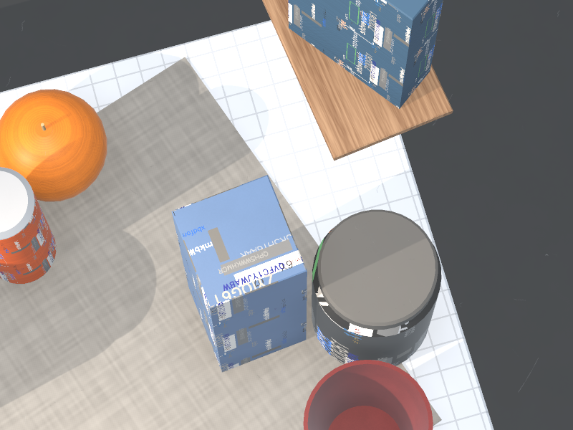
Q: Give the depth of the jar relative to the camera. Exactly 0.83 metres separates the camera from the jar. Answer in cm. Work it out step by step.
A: Distance ~ 83.0 cm (as stated)
Answer: 83.0 cm
